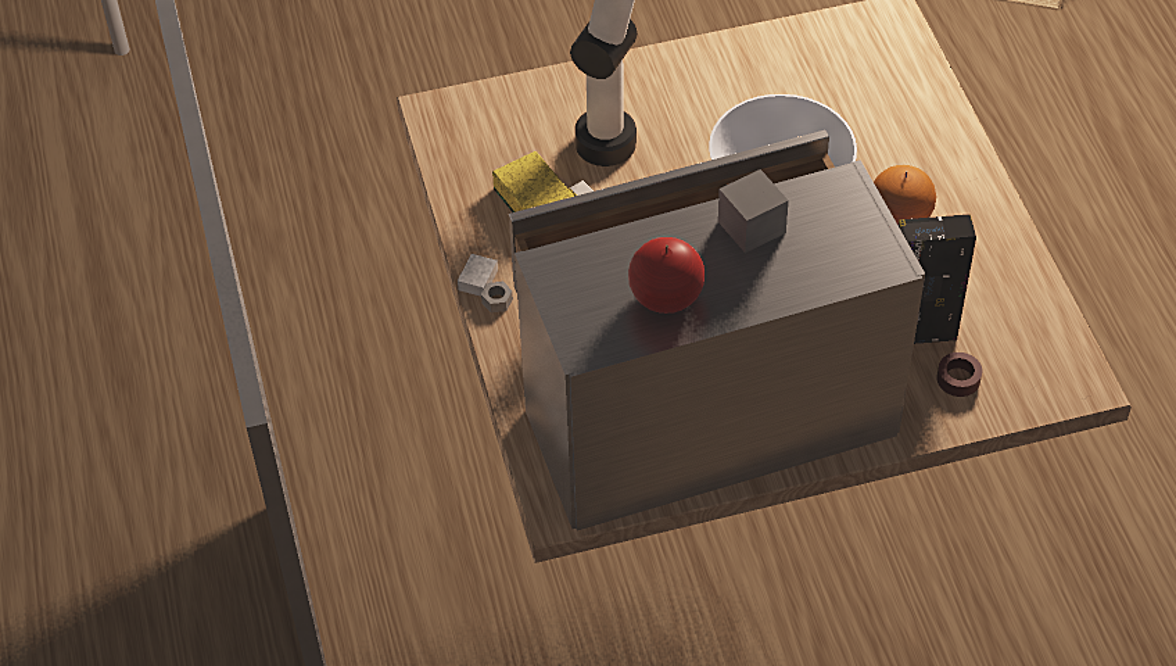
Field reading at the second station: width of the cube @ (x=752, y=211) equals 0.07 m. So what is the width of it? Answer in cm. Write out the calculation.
Physical size = 7.0 cm (as stated)
So the width is 7.0 cm.
